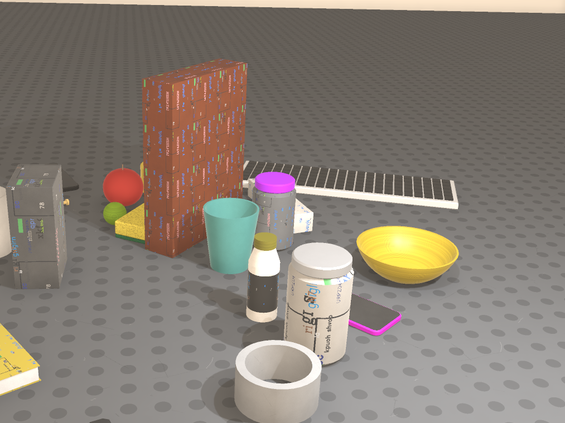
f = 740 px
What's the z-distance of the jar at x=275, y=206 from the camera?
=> 46.2 inches.
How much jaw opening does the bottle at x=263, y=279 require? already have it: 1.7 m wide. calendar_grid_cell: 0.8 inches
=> That 1.7 m doesn't fit this picture. I'd estimate 1.7 inches.
